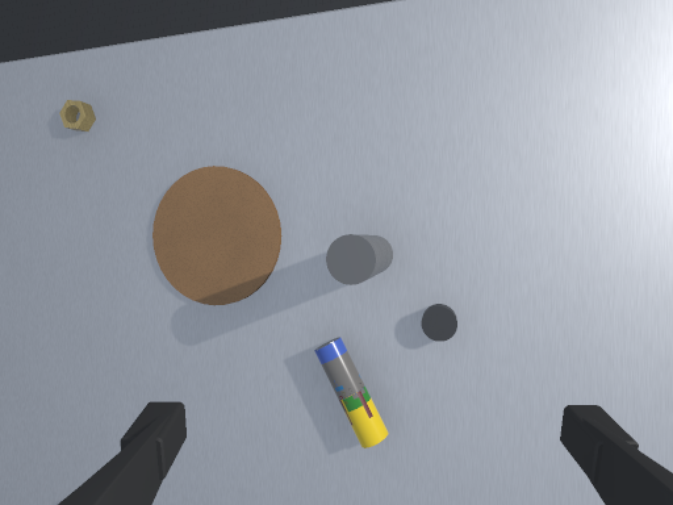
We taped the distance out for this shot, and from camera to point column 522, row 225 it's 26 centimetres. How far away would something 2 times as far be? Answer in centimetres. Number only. 52
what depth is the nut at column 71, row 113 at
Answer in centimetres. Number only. 32.3
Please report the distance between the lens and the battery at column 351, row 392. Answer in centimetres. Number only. 26.8
